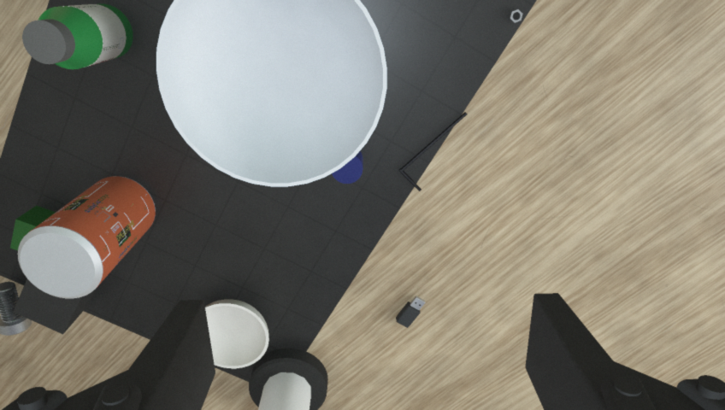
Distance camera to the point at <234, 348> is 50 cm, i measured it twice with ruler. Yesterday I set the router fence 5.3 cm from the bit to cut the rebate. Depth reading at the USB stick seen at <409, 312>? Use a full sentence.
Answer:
The distance between the lens and the USB stick seen at <409, 312> is 48.4 cm.
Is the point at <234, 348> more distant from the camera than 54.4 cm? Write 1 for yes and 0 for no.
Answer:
0
